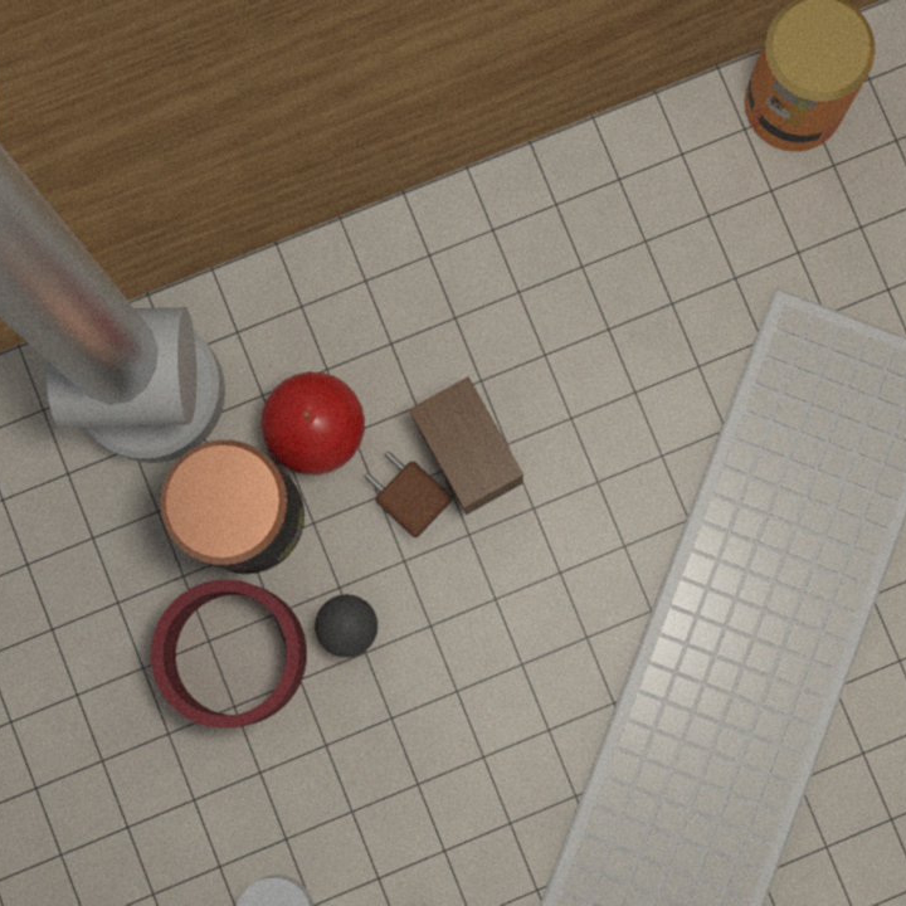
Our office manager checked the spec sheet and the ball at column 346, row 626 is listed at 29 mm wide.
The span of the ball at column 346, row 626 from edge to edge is 29 mm.
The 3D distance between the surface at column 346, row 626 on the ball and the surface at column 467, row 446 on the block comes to 102 mm.
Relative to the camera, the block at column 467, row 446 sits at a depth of 935 mm.
